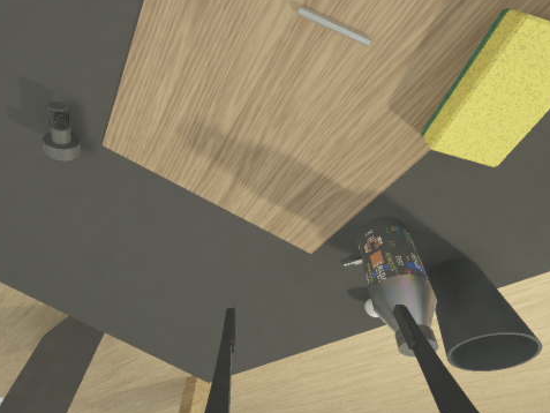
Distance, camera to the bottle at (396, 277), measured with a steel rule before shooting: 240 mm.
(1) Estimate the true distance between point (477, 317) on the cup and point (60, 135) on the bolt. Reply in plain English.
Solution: A straight line from point (477, 317) on the cup to point (60, 135) on the bolt would be 365 mm long.
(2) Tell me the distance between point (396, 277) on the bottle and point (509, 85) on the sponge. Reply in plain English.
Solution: Straight-line distance, point (396, 277) on the bottle to point (509, 85) on the sponge: 137 mm.
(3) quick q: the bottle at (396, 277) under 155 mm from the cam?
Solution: No
